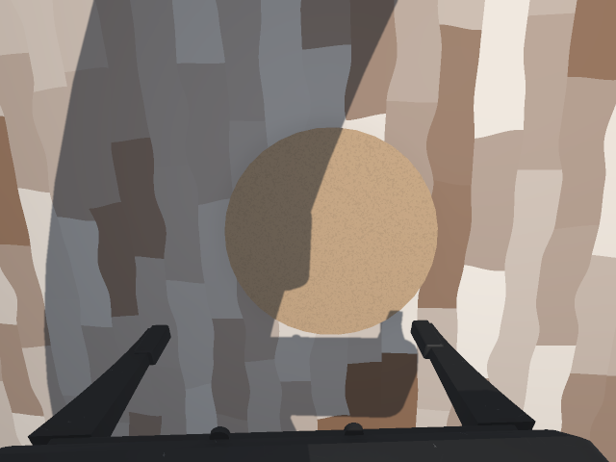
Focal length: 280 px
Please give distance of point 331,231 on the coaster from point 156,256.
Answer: 0.095m.
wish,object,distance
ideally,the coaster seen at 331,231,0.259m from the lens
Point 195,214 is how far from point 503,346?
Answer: 0.176m.
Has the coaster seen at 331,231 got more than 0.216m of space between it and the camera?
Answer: No.
